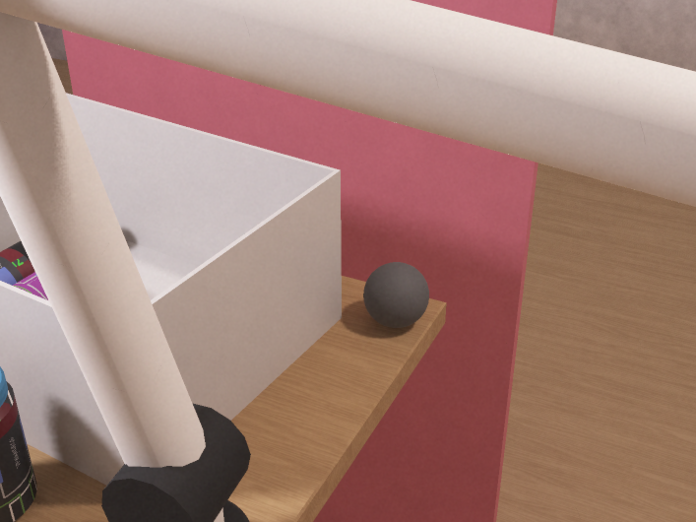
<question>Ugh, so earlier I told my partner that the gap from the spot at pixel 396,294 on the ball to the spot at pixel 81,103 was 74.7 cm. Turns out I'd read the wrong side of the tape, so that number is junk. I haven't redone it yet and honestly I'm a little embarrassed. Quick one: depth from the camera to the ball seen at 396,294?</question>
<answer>Approximately 90.8 cm</answer>
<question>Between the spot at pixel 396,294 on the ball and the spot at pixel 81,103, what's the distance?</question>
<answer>Approximately 41.2 cm</answer>
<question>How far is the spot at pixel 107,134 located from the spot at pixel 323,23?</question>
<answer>Approximately 66.5 cm</answer>
